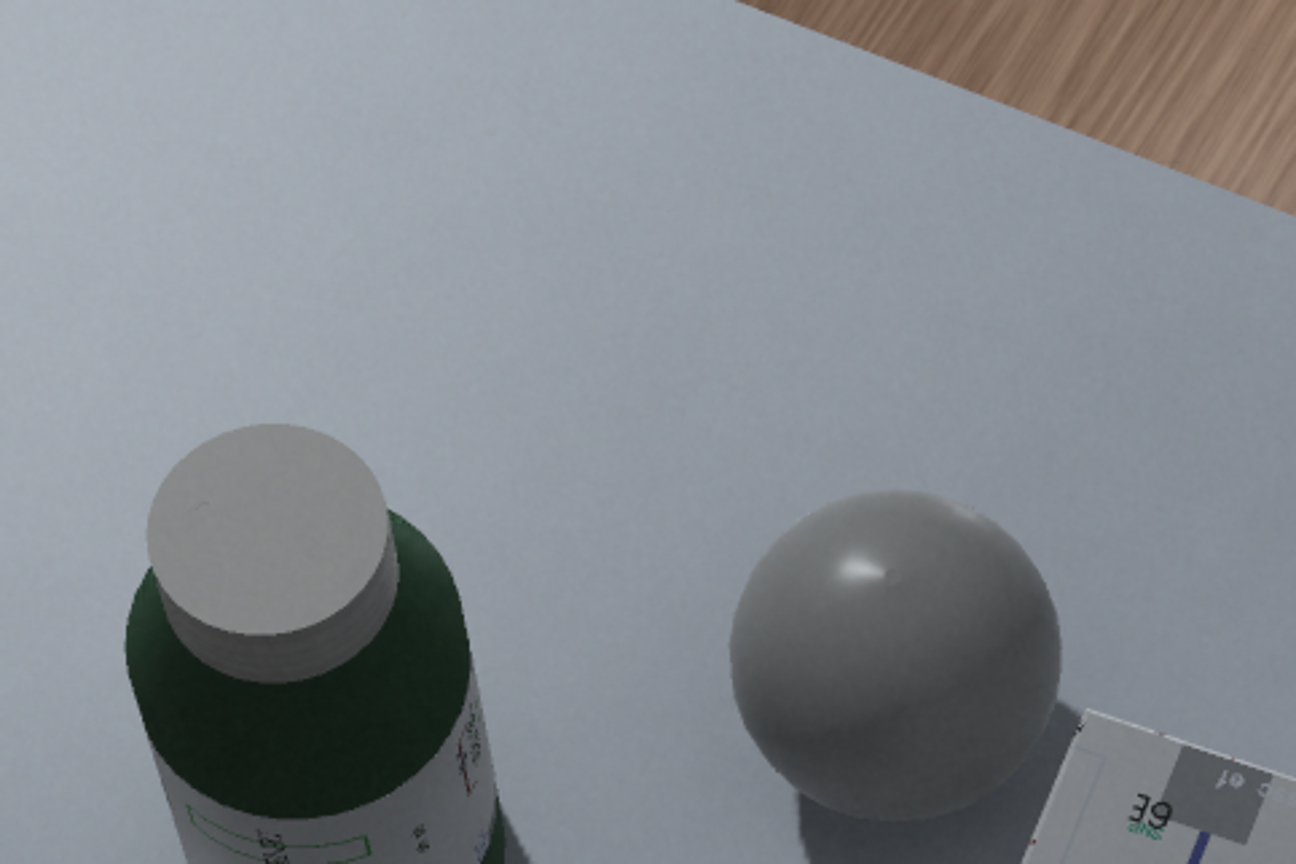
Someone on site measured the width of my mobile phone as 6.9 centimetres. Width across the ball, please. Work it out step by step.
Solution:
Distance from the camera ≈ 73.6 cm
Edges: (731, 654), (1061, 654)
Apparent span = 1061 - 731 = 330 px
Focal length ≈ 5410 px
Real span = distance from the camera × apparent span / focal length = 73.6 × 330 / 5410 = 4.5 cm
